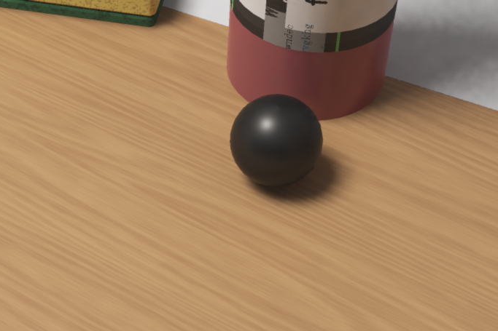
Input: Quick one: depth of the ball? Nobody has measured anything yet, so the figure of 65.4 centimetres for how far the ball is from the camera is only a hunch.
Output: About 52.1 centimetres.
